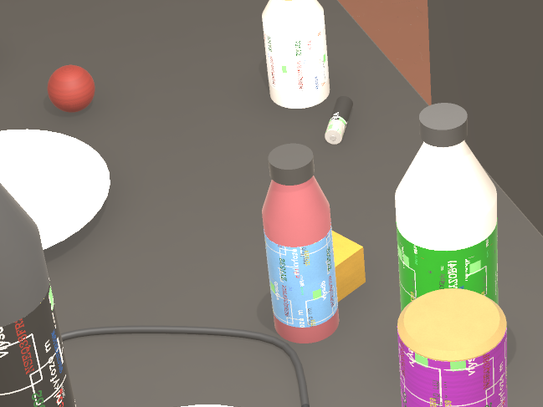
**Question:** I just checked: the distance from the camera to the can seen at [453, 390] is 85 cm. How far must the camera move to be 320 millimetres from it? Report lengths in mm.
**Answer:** 530

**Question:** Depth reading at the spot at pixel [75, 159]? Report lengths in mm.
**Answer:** 1144

